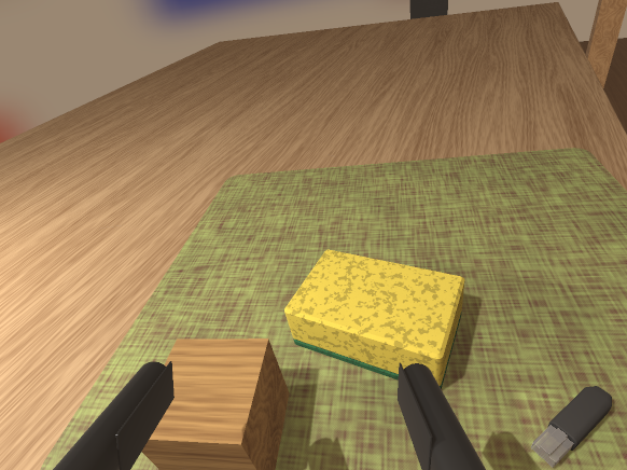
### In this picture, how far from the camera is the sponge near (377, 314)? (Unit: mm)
Estimated at 236 mm.

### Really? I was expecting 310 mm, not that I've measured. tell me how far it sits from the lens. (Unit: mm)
Close to 236 mm.

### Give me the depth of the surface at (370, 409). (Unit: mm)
About 228 mm.

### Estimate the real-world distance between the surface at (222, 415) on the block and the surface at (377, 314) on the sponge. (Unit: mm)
Roughly 107 mm.

